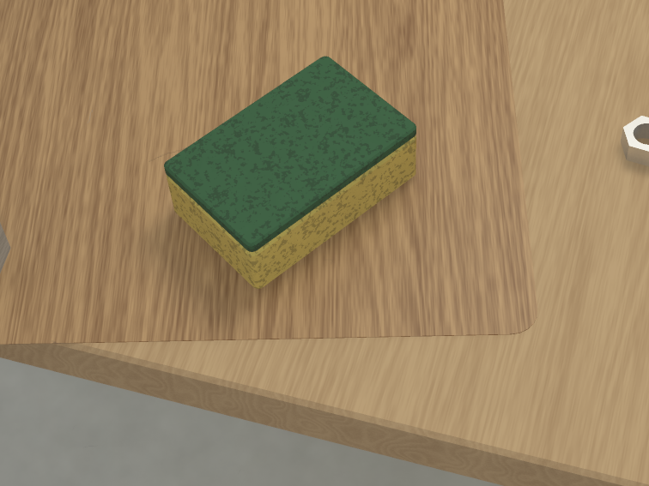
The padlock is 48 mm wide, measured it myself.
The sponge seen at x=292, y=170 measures 69 mm across.
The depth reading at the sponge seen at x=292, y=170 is 552 mm.
